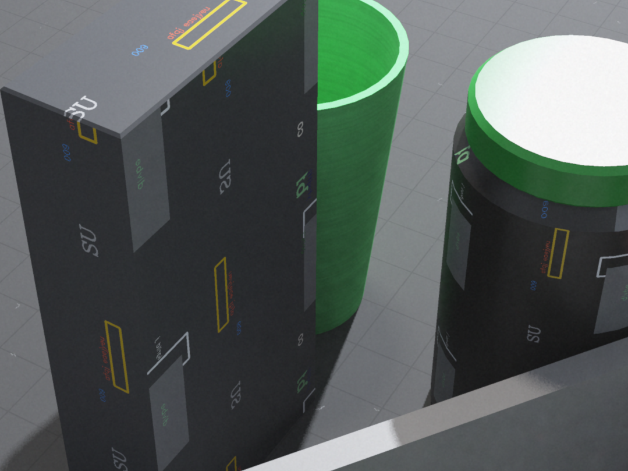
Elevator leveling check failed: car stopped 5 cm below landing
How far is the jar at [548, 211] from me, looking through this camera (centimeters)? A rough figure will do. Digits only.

38

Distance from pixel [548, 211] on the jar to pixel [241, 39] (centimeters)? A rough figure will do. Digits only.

10

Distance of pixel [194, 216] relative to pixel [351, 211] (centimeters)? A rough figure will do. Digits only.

12

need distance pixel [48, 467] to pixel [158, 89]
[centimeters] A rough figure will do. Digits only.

19

